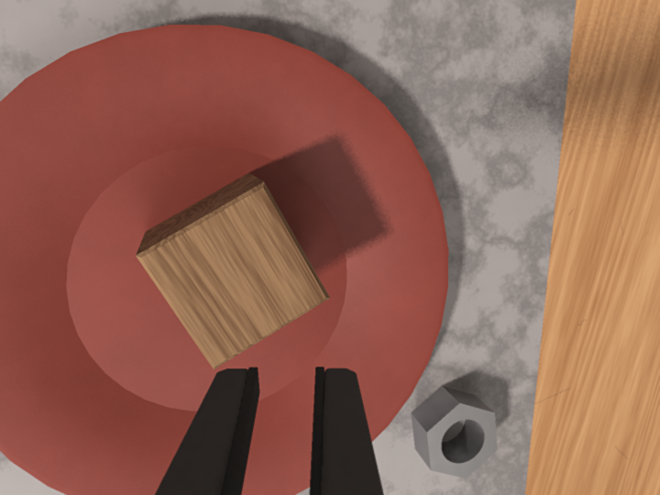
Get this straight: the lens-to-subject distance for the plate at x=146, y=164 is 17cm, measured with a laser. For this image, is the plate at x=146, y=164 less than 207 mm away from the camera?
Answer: Yep
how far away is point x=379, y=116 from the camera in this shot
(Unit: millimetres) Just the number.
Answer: 176
